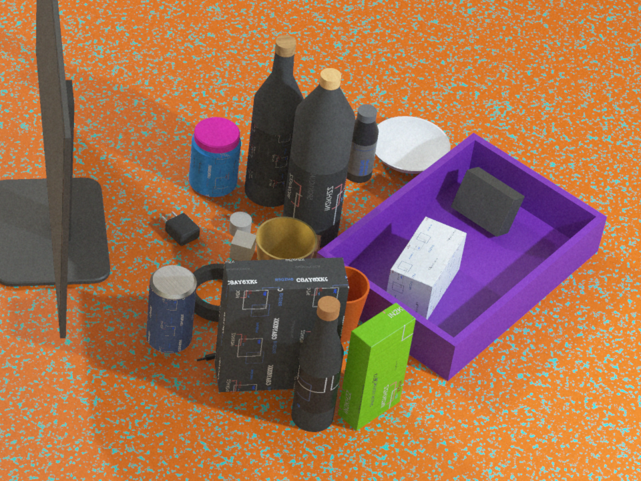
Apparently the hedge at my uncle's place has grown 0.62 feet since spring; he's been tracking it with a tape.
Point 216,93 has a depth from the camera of 12 feet.
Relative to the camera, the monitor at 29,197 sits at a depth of 11 feet.
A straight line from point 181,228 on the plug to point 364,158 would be 1 foot long.
